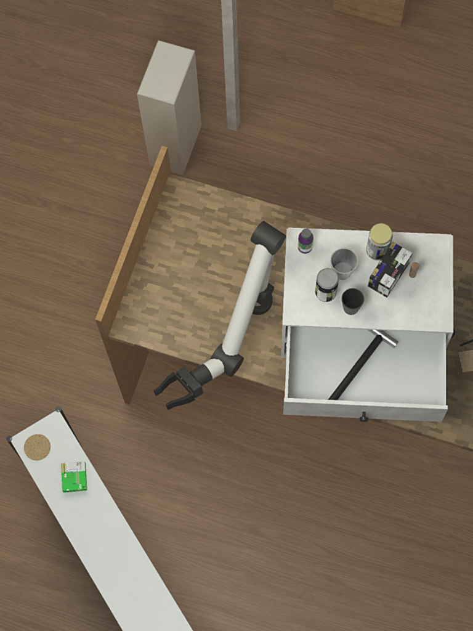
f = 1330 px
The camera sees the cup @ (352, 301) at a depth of 404 cm.
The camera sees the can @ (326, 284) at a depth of 393 cm.
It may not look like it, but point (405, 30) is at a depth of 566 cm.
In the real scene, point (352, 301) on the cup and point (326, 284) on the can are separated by 15 cm, point to point.
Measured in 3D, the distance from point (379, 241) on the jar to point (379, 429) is 131 cm.
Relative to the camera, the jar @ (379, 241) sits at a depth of 396 cm.
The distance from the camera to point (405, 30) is 566 cm.
